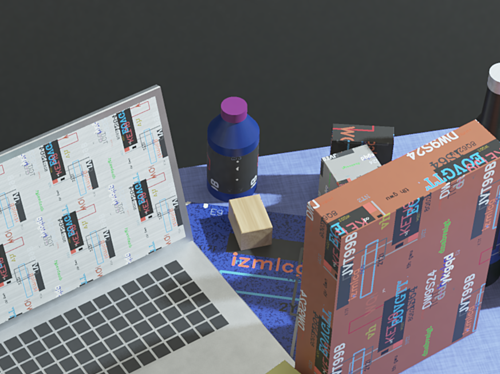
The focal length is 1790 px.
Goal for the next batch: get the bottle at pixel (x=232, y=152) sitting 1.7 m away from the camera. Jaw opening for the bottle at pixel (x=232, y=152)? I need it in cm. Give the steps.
Distance ~ 208.2 cm
Opposite edges: (207, 148), (258, 150)
Span in the image = sqrt((258 - 207)**2 + (150 - 148)**2) = 51 px
Actual span = distance * span in the image / focal length = 208.2 * 51 / 1790 = 5.9 cm
